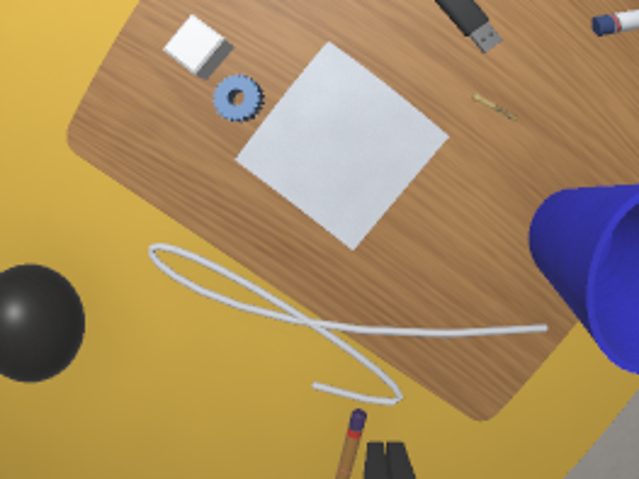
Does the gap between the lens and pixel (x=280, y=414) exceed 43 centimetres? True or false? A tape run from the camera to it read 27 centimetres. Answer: false
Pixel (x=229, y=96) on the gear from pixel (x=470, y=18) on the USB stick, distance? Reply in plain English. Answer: Straight line: 12 centimetres.
